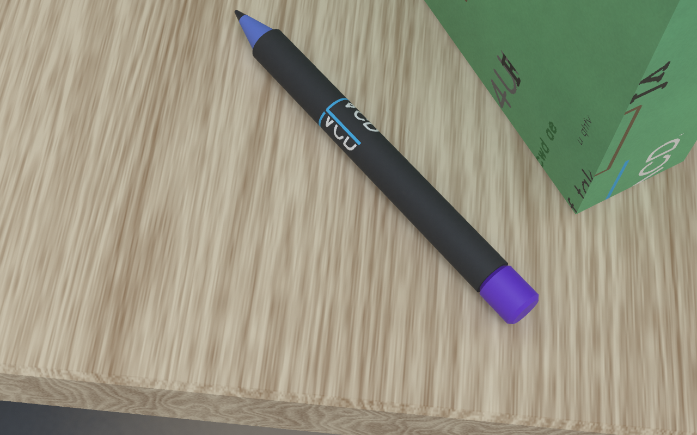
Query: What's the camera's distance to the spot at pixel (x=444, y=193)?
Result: 26.3 centimeters.
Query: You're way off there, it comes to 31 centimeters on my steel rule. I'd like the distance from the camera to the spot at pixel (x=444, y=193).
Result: 31 centimeters.
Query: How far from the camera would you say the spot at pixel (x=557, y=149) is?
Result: 29.9 centimeters.
